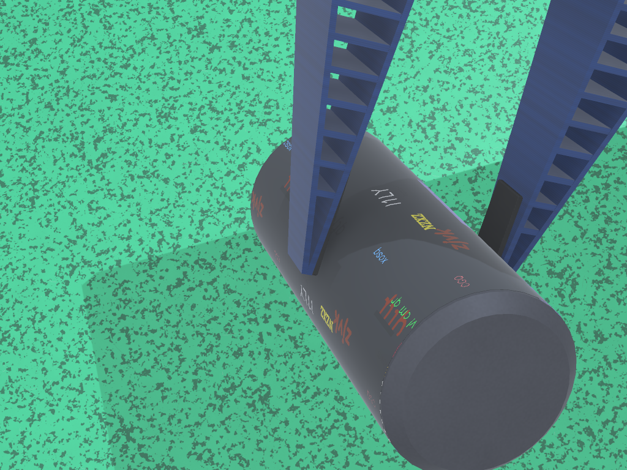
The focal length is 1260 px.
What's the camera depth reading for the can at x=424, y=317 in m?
0.302 meters
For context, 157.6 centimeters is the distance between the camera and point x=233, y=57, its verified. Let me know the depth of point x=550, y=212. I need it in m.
0.343 meters
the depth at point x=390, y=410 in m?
0.288 meters
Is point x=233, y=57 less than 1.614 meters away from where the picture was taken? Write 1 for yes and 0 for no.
1
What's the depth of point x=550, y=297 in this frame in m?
1.385 meters
